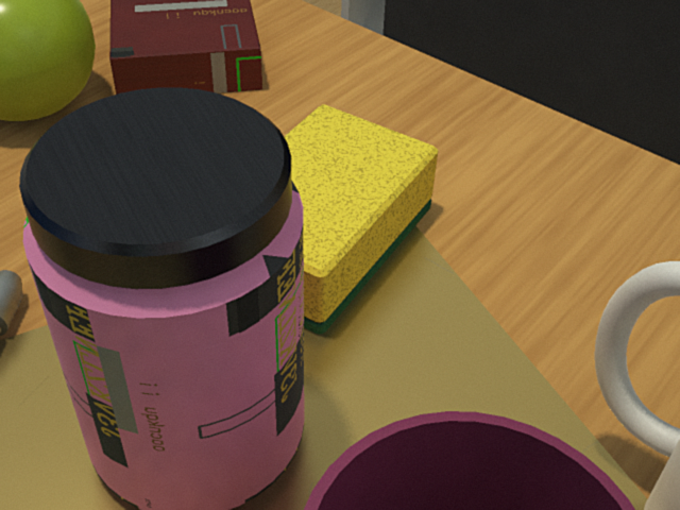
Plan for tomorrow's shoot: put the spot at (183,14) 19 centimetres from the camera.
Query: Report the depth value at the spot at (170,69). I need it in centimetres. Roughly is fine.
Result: 45 centimetres.
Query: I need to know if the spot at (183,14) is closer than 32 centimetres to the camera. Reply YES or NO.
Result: NO.
